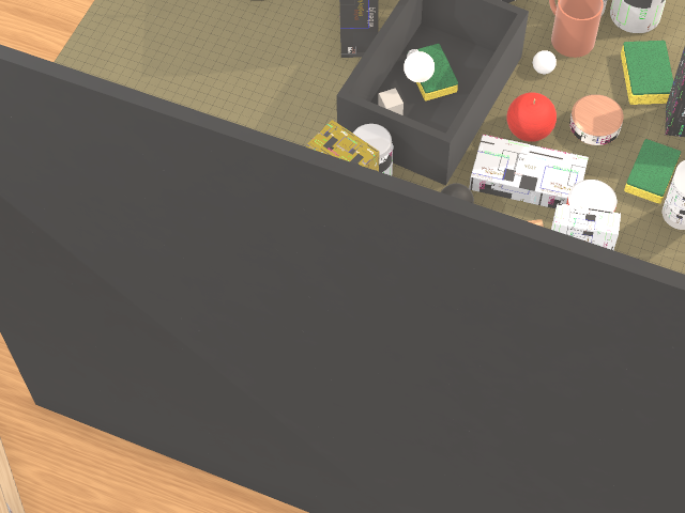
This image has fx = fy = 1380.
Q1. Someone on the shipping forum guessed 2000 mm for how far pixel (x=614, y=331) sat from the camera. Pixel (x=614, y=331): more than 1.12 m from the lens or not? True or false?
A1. True.

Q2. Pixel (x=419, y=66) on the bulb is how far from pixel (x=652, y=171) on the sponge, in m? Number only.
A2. 0.41

